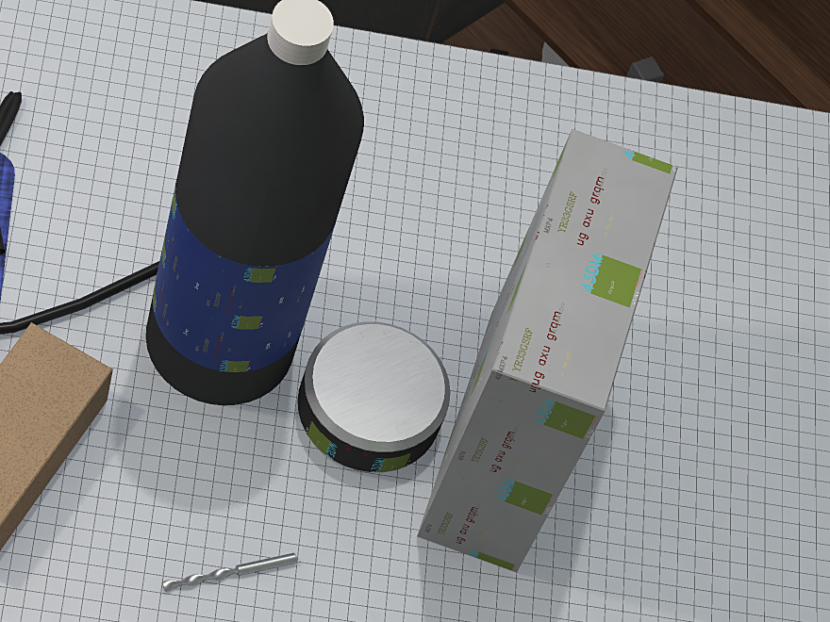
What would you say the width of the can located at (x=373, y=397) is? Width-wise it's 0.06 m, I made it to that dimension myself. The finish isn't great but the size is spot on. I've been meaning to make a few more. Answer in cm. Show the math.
Actual span = 6.0 cm (given)
Answer: 6.0 cm
